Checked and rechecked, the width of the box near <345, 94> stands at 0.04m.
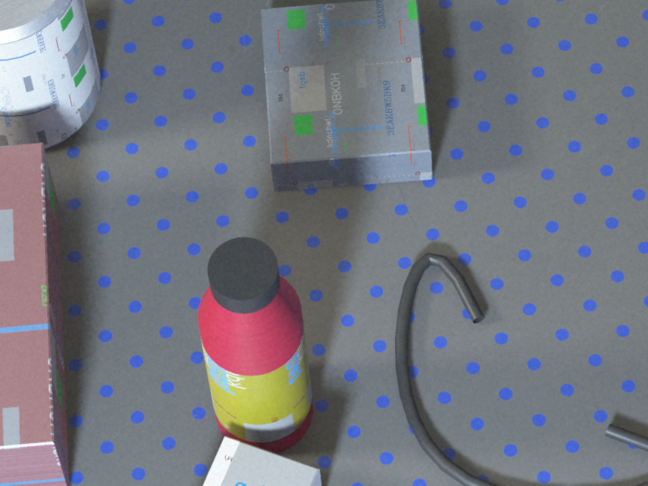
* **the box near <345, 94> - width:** 0.04m
